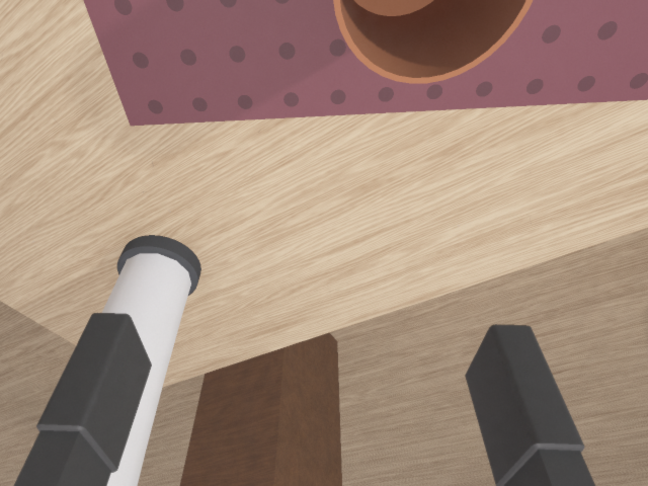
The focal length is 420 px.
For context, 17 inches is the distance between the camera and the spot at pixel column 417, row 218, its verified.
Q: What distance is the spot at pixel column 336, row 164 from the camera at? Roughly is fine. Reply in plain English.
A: The depth is 15 inches.
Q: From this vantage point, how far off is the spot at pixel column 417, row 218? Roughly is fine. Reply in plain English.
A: That's 17 inches.
